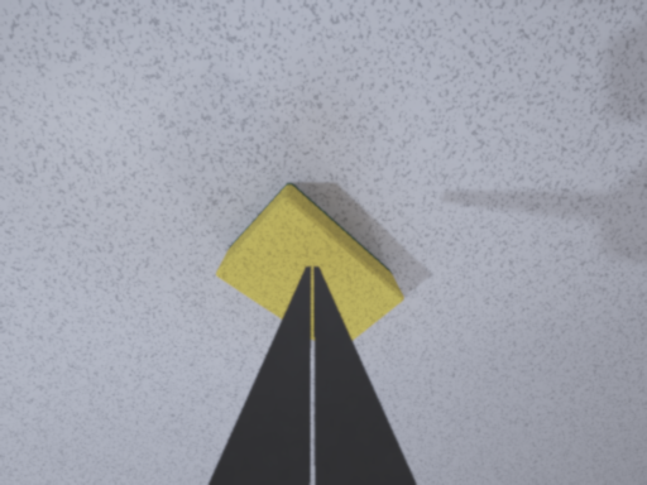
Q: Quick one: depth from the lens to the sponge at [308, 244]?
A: I'd estimate 6.9 in.
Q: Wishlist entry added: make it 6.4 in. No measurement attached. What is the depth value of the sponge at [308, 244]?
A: That's 6.9 in.
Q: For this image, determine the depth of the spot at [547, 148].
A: 7.7 in from the camera.
